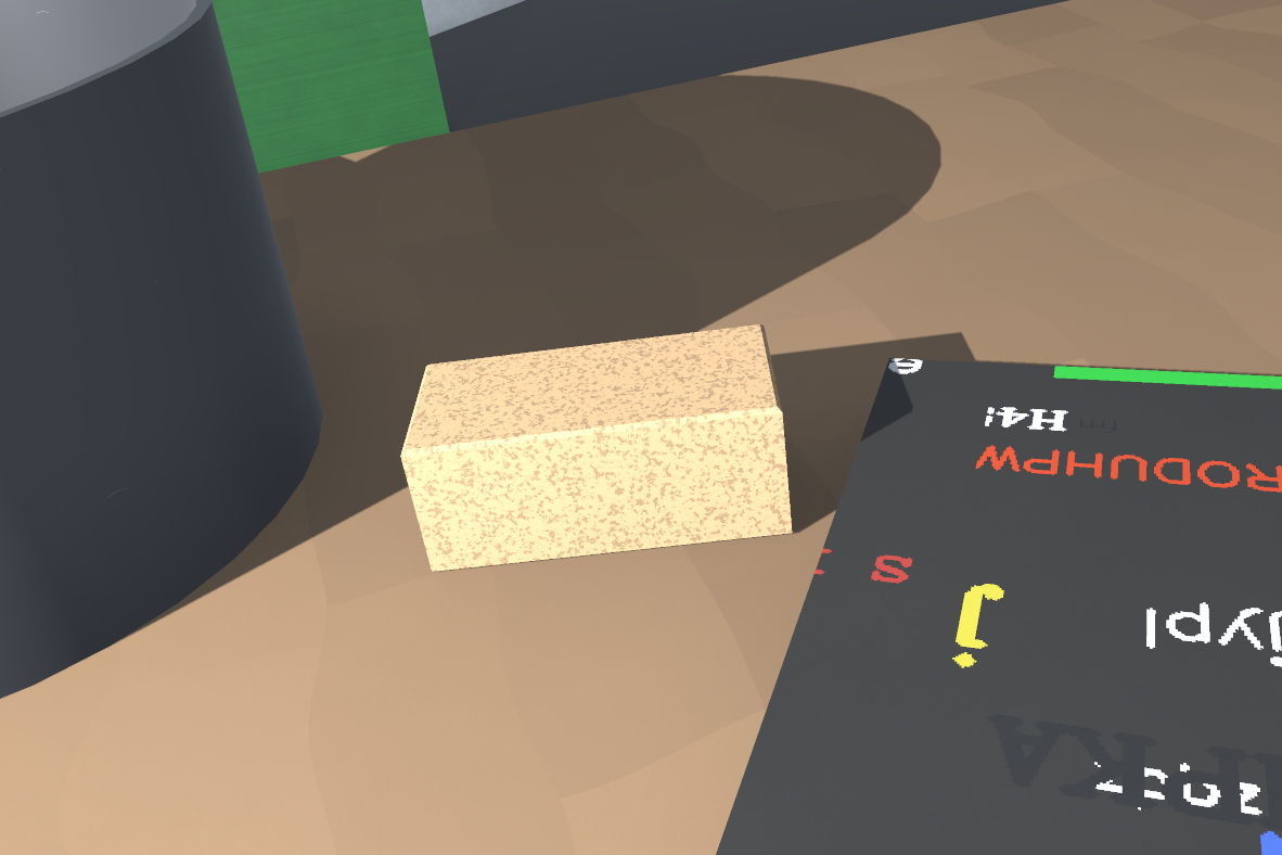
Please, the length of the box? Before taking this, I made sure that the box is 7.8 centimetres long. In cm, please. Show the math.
Real size = 7.8 cm (your figure)
Answer: 7.8 cm
